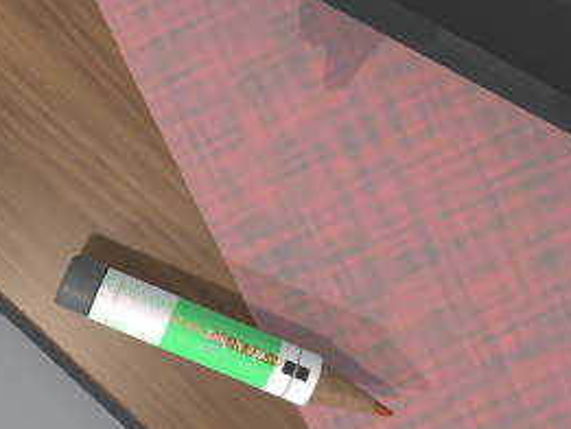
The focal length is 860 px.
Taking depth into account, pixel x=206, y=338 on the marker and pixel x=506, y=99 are 0.13 meters apart.
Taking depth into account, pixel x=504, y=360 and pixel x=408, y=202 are 0.07 meters apart.
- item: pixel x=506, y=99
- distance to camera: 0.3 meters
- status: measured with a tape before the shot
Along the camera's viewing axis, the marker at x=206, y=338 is 0.29 meters out.
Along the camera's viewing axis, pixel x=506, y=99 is 0.3 meters out.
